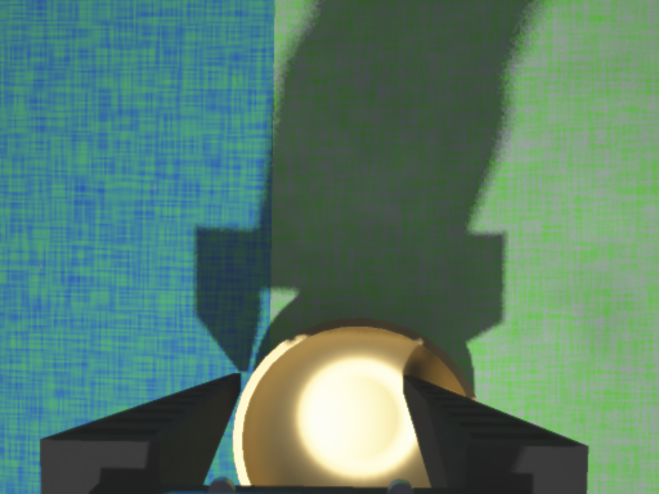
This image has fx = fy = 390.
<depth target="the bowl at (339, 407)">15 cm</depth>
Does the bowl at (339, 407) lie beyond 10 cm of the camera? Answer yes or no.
yes
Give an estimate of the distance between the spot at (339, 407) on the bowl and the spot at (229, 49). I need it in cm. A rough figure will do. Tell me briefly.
It comes to 15 cm.
